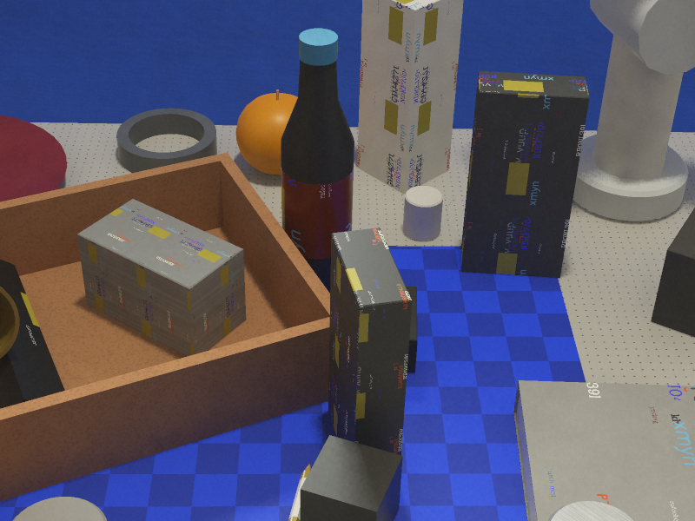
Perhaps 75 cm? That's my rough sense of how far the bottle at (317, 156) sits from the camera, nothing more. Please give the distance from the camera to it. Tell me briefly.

It's roughly 94 cm from the lens.

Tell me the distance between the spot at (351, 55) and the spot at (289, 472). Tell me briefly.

It comes to 60 cm.

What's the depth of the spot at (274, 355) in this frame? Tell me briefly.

The camera is 87 cm from the spot at (274, 355).

